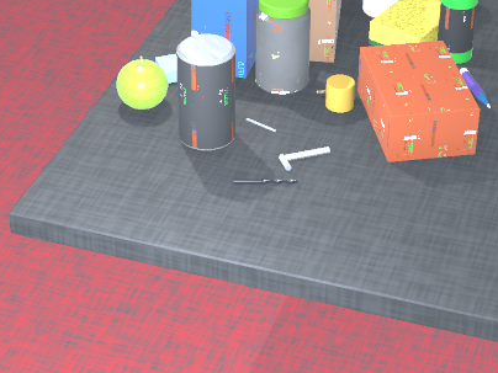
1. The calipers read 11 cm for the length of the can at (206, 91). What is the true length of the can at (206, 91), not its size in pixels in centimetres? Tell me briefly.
11 cm end to end.
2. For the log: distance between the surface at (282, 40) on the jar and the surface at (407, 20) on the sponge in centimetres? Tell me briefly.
Straight line: 18 cm.
